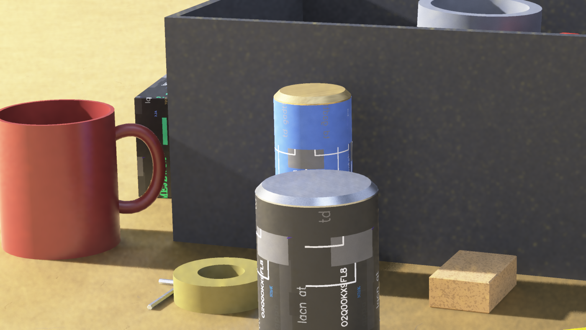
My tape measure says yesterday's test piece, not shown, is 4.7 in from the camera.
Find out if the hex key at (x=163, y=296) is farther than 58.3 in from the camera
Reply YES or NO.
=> NO
